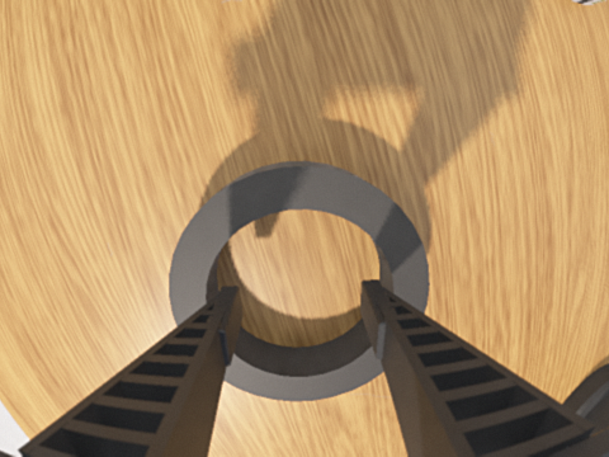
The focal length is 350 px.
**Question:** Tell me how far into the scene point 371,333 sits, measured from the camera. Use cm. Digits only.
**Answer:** 10.8

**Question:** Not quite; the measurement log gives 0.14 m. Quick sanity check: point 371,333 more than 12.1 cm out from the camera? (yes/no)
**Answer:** yes

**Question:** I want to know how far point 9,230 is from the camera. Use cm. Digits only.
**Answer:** 18.7

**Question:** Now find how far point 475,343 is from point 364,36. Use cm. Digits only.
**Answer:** 22

